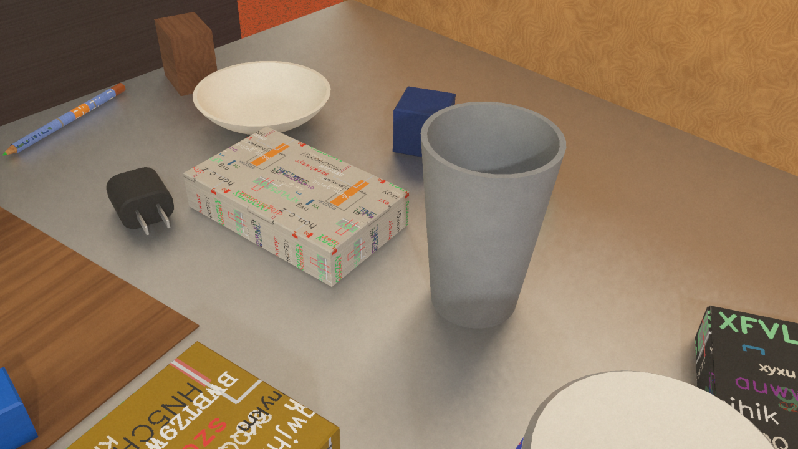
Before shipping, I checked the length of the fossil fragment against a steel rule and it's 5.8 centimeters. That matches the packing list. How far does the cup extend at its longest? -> 11.5 centimeters
